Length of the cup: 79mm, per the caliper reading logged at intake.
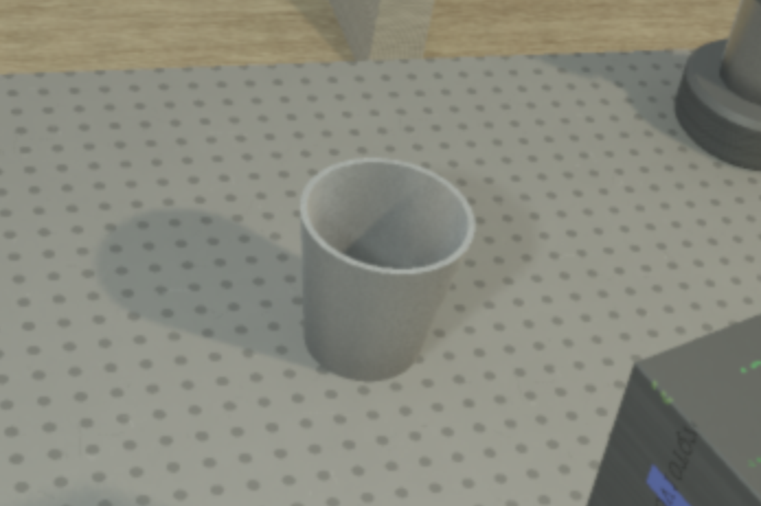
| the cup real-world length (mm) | 79 |
